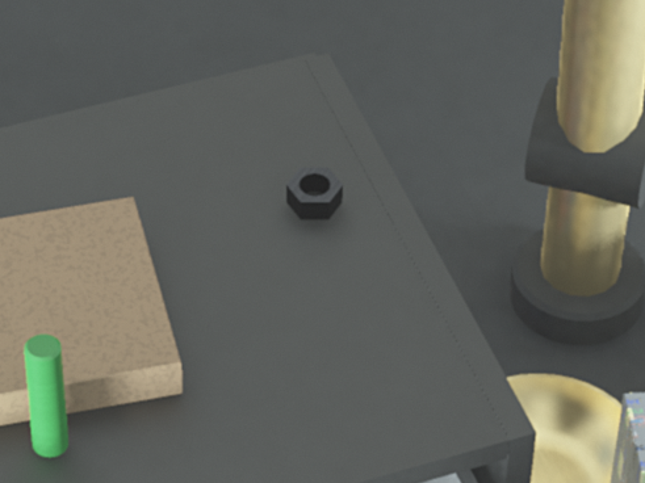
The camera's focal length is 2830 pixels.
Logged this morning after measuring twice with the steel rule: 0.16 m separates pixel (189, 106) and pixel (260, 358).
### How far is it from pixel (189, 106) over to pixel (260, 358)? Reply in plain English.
I get 0.16 m.

